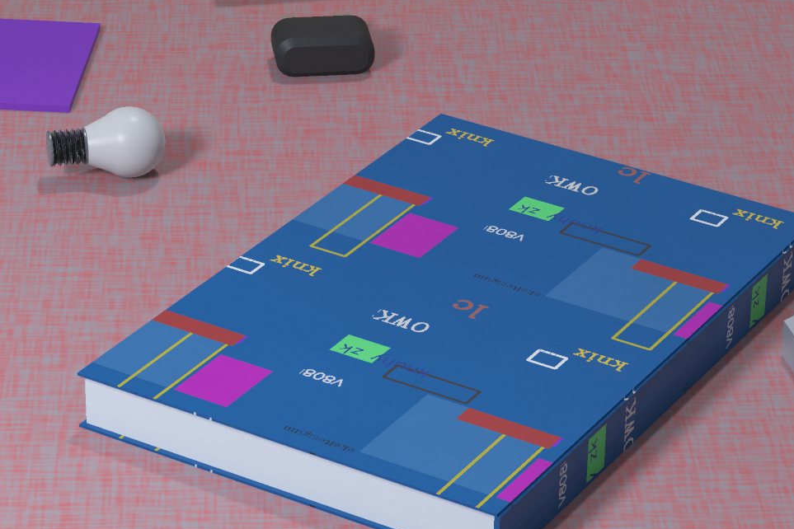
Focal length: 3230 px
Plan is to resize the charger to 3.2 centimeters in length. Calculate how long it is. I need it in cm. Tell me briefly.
4 centimeters end to end.
